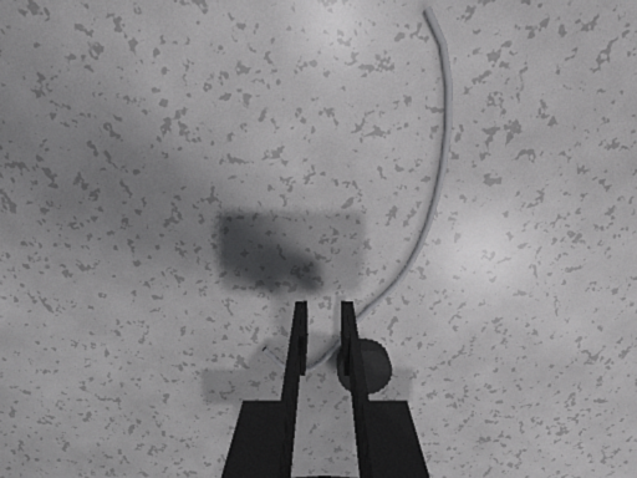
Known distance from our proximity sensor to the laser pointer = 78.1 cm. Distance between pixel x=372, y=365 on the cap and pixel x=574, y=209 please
13.9 cm
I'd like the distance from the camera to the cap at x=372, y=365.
19.8 cm
